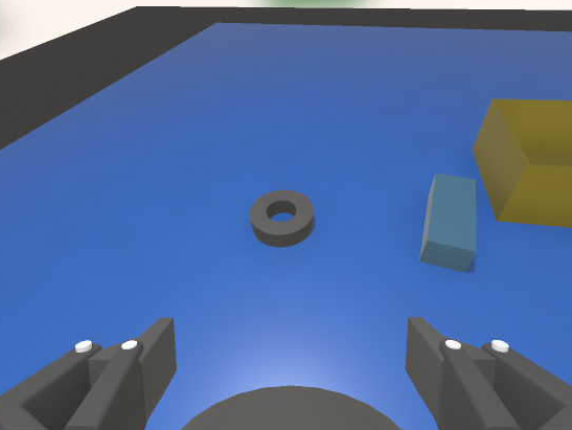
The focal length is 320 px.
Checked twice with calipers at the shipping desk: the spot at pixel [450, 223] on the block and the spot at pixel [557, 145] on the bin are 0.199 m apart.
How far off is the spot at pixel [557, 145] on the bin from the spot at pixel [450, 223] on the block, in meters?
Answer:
0.199 m
